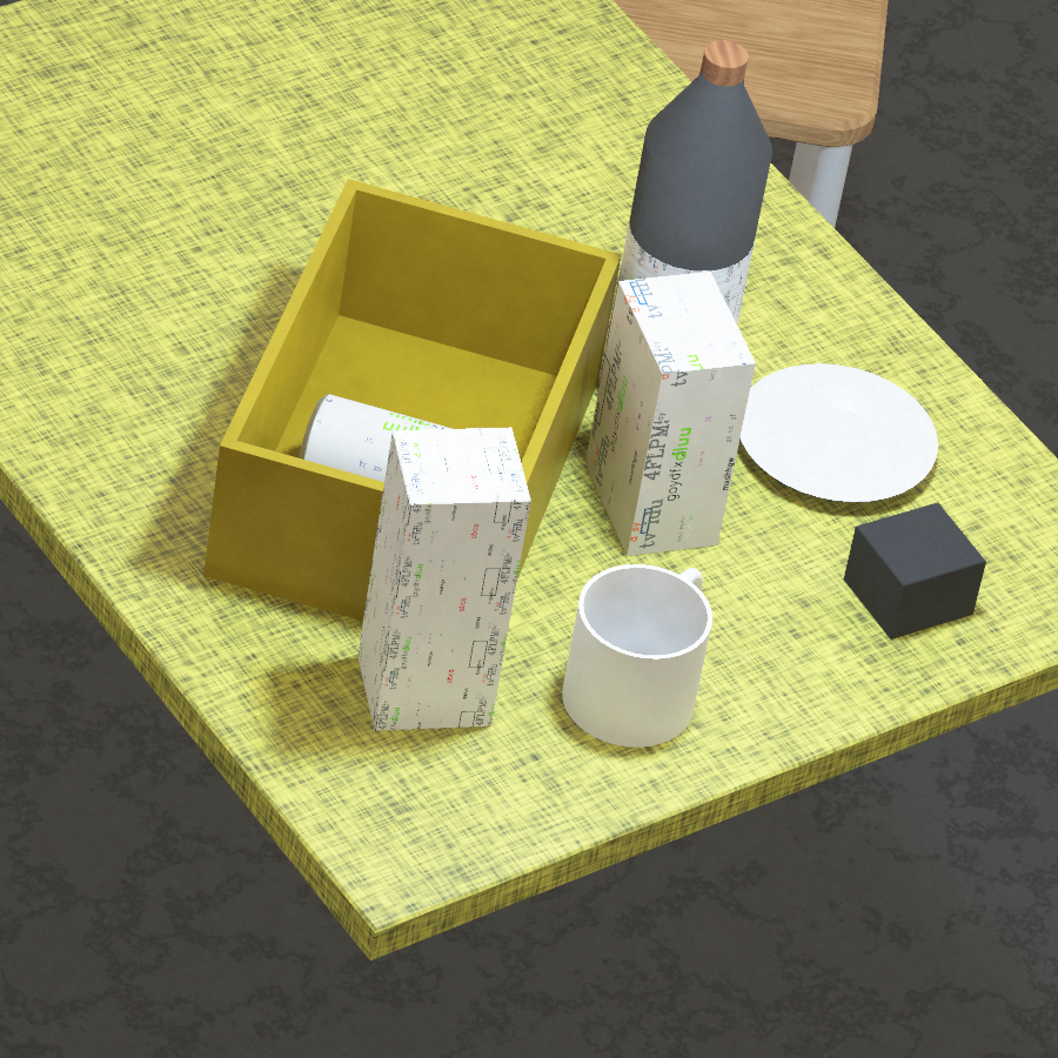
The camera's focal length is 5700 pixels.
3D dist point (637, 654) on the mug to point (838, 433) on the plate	0.37 m
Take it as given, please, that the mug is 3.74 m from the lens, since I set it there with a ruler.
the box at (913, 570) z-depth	3.88 m
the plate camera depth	4.05 m
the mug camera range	3.74 m
